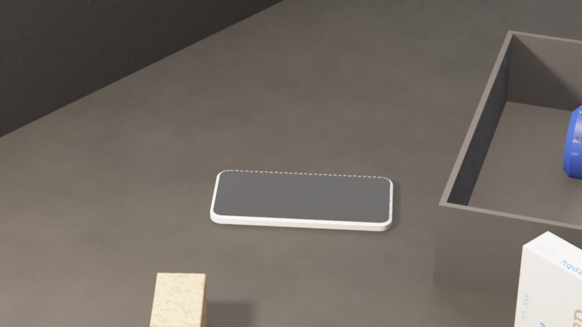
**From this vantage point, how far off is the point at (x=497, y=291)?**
1.29 m.

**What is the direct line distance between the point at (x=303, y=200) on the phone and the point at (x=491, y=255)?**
0.19 m.

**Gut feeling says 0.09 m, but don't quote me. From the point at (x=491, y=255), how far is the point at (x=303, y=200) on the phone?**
0.19 m.

